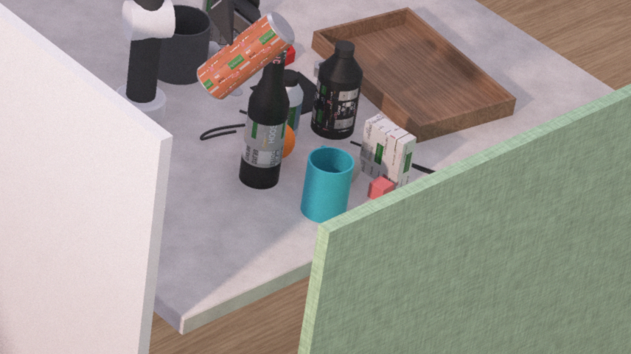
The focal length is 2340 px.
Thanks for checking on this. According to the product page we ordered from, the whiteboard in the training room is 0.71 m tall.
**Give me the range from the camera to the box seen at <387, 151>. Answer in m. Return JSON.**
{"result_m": 3.48}

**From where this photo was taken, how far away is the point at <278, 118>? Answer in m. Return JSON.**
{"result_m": 3.4}

